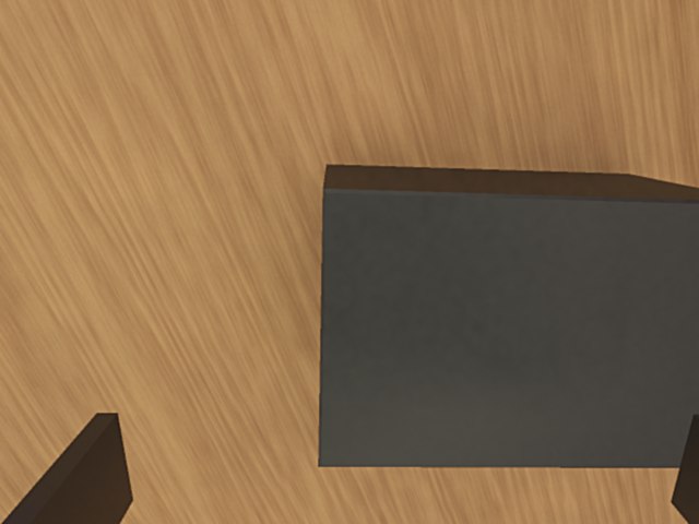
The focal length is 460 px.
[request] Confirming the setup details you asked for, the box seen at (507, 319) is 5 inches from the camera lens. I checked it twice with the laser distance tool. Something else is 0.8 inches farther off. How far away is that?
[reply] That would be 5.8 inches.
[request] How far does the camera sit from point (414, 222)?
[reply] It's 4.6 inches away.
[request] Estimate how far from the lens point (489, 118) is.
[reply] That's 6.7 inches.
